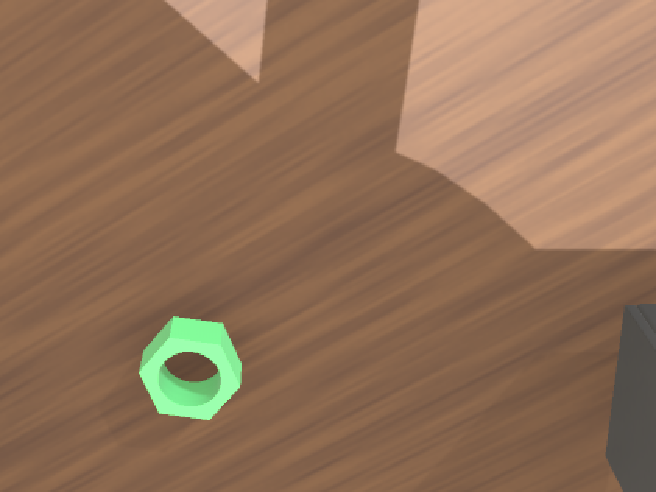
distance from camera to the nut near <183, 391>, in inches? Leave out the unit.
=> 5
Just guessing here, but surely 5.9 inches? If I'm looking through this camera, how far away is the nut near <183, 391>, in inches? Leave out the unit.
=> 5
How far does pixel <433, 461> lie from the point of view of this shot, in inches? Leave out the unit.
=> 5.3
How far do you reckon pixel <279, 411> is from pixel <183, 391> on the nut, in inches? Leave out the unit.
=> 0.5
